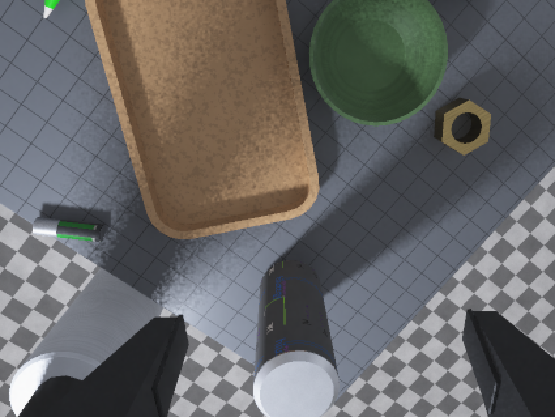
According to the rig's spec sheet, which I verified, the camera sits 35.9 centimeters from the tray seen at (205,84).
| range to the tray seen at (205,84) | 35.9 centimeters |
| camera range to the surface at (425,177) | 38.7 centimeters |
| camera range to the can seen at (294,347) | 29.1 centimeters |
